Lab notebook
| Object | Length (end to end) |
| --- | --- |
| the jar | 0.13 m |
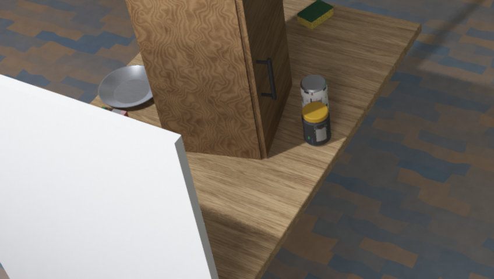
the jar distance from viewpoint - 2.3 m
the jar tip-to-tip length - 0.13 m
